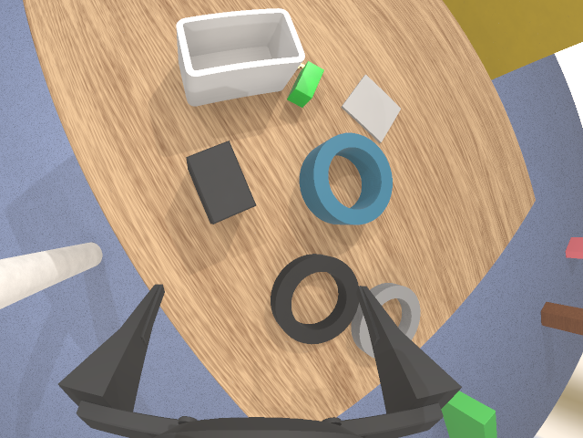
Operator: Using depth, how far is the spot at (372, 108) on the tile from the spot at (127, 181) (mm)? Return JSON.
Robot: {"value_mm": 354}
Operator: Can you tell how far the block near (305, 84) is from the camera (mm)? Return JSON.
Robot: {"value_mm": 341}
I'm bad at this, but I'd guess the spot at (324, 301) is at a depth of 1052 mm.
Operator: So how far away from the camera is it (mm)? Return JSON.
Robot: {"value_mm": 384}
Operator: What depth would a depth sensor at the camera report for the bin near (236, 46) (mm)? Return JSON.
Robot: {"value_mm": 340}
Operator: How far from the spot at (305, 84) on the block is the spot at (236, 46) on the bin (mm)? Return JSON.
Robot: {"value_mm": 109}
